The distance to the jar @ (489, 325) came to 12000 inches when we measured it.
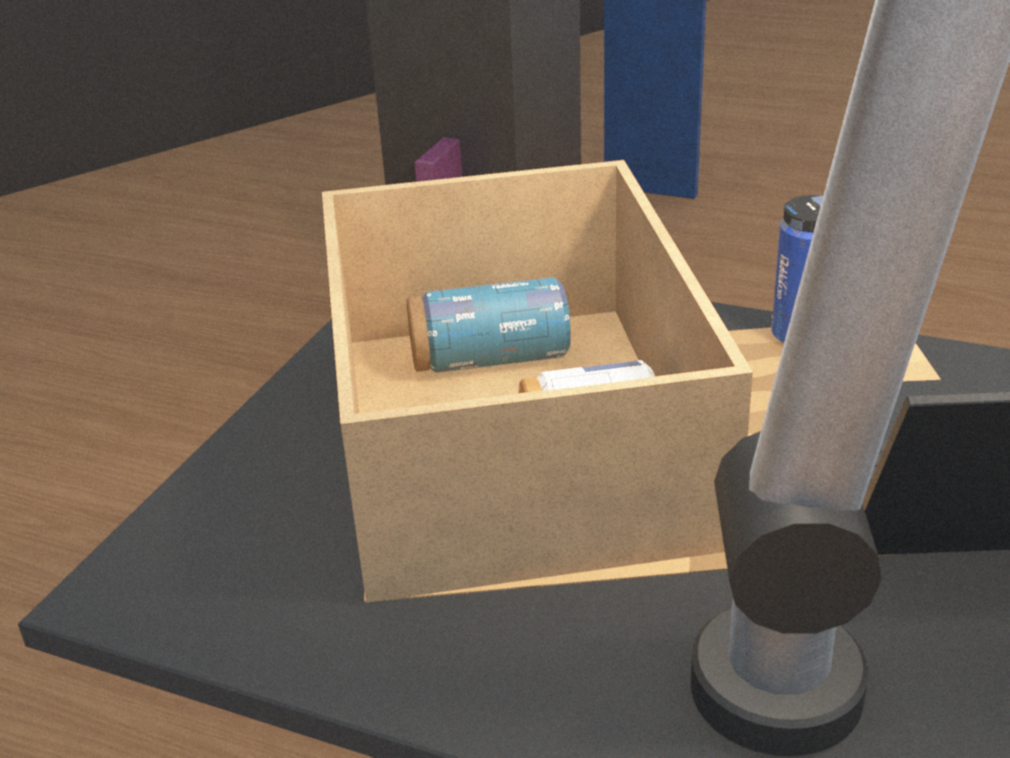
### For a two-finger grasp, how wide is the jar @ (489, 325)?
3.1 inches

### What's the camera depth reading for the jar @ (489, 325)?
About 46.6 inches, going by the photo. Is 12000 inches a typo?

